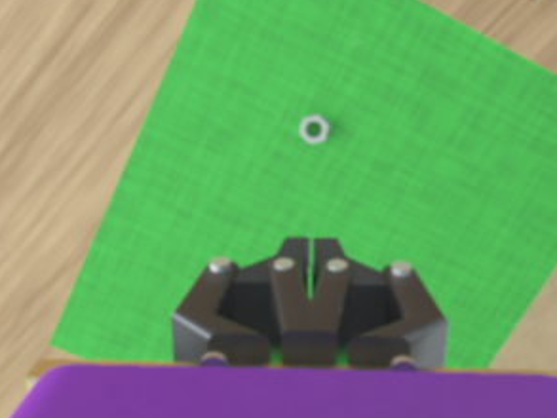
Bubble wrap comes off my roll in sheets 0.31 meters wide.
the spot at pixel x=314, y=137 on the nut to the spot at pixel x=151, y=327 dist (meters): 0.211
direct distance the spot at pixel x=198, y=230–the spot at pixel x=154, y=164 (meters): 0.062
